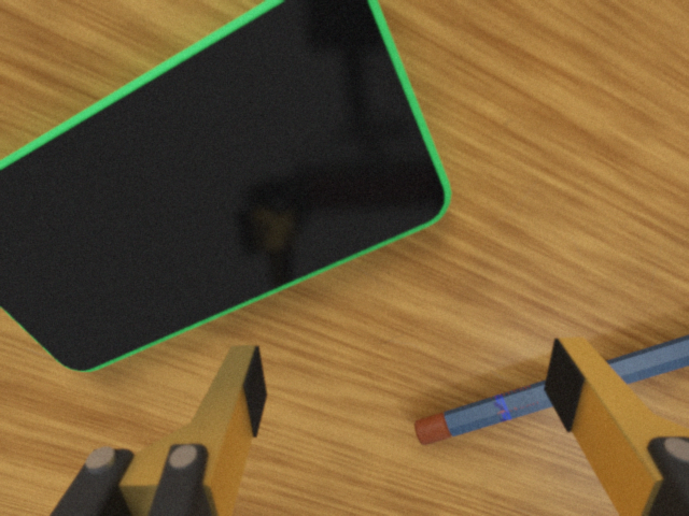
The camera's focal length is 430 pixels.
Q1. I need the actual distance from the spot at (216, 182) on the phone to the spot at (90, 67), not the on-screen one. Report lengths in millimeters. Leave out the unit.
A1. 43

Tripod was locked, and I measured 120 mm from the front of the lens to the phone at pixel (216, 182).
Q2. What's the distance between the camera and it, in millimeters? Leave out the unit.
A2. 120

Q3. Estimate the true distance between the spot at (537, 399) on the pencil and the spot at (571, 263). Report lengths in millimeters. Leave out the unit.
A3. 53

